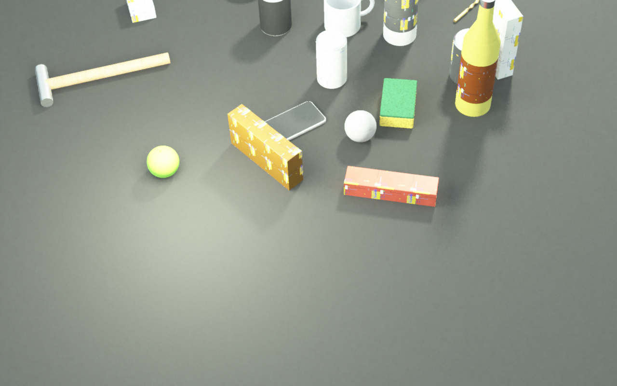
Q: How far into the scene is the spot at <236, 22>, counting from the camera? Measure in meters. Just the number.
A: 2.39
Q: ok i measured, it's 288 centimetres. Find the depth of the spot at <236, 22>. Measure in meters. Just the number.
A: 2.88
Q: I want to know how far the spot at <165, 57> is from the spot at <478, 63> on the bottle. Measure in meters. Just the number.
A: 0.85
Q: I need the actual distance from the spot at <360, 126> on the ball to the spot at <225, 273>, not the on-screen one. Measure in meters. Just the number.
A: 0.51
